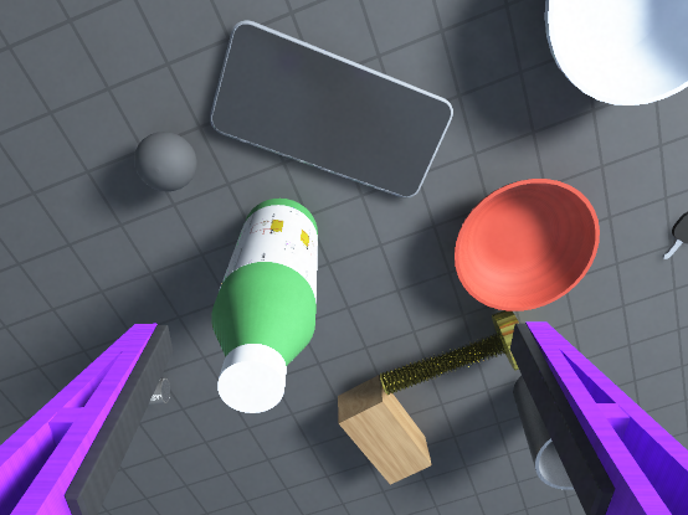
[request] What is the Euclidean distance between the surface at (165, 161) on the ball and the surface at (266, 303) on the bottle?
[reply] 5.2 inches
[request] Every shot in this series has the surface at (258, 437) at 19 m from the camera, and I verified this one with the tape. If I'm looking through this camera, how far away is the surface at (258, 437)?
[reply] That 19 m doesn't fit this picture. I'd estimate 19 inches.
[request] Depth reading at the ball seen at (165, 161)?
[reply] 12.8 inches
